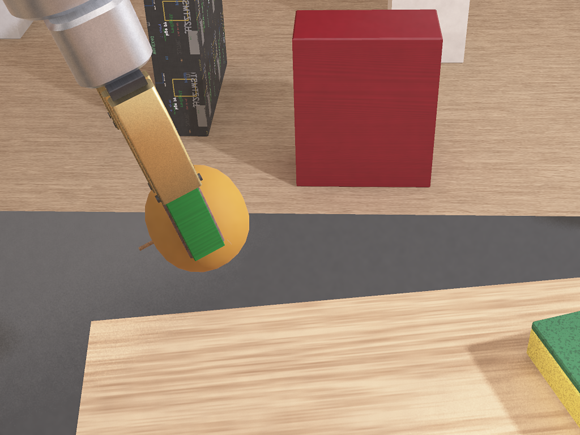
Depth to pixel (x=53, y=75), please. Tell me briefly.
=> 2.915 m or so.
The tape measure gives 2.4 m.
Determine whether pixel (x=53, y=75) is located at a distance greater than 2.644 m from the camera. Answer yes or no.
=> No
